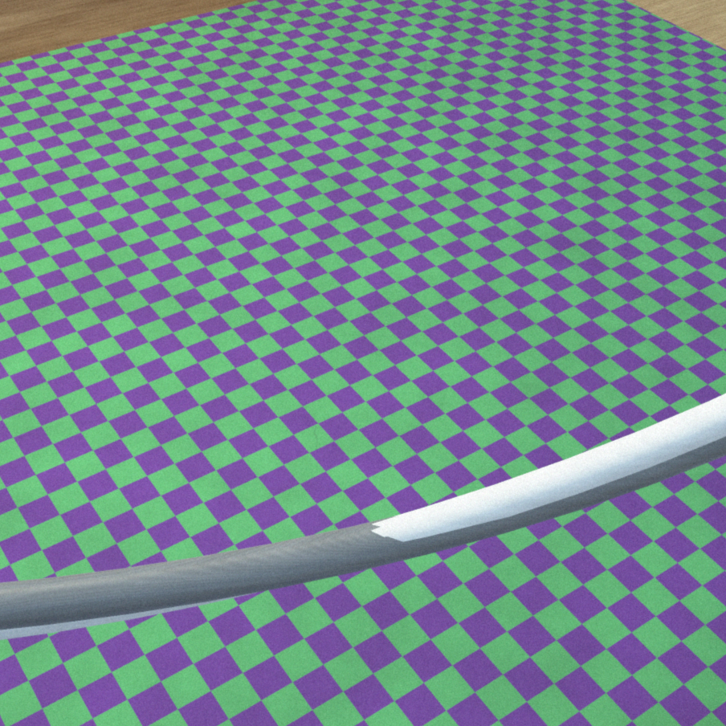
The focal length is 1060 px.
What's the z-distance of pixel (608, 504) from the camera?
Approximately 61 cm.
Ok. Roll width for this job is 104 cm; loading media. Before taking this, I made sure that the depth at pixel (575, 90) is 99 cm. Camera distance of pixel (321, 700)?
Approximately 51 cm.
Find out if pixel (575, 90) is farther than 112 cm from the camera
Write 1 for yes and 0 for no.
0
